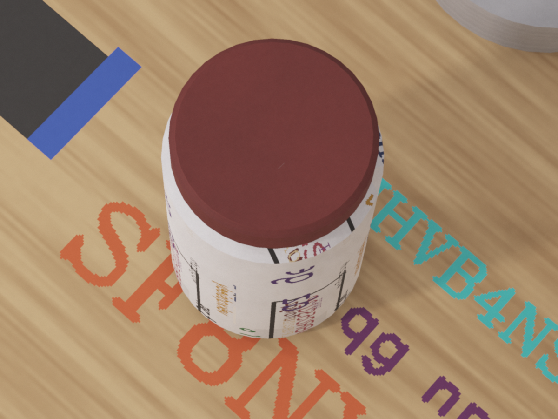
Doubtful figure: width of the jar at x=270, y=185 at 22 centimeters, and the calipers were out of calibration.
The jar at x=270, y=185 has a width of 7 centimeters.
